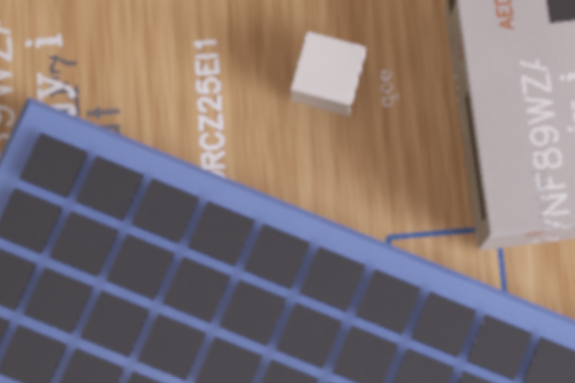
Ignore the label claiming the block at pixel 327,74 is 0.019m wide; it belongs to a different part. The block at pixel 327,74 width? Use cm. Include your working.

Depth ≈ 59.7 cm
Edge pixels: (299, 66), (356, 81)
Apparent span = sqrt((356 - 299)^2 + (81 - 66)^2) = 59 px
Focal length ≈ 1850 px
Real span = depth * apparent span / focal length = 59.7 * 59 / 1850 = 1.9 cm
